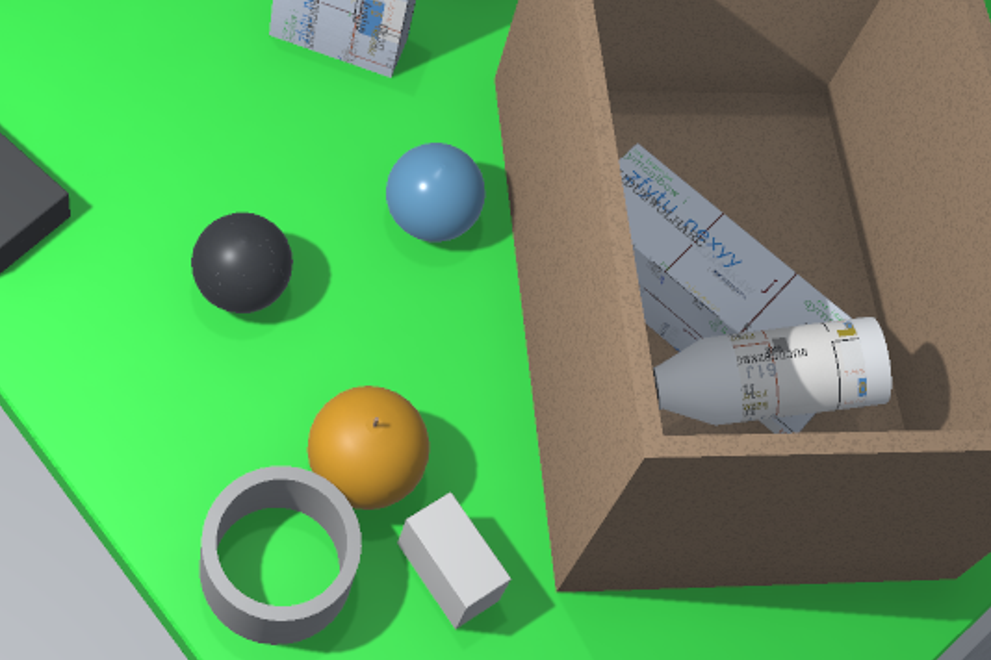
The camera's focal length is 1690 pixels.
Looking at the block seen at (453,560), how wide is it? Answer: 1.7 in.
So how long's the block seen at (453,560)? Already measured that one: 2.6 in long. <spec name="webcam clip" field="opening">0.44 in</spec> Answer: 2.6 in.
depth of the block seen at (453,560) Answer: 38.2 in.
